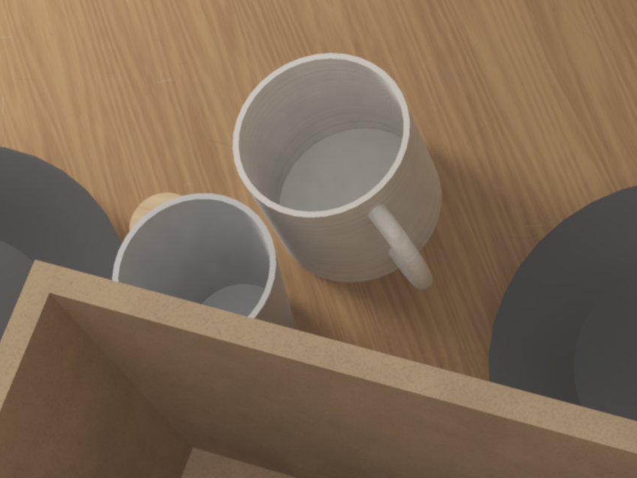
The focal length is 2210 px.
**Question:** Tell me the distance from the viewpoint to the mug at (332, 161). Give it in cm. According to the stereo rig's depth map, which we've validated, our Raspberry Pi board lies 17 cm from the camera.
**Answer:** 119.2

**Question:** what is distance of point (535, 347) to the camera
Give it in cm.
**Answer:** 111.4

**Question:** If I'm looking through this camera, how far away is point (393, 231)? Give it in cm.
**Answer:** 108.7

